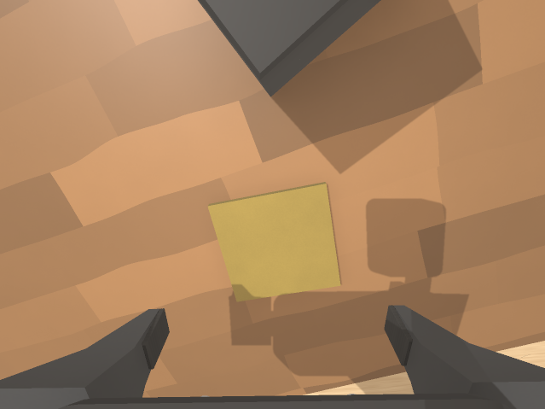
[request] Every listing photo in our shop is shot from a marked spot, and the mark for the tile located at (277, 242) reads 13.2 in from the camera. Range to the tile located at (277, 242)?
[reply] 13.2 in
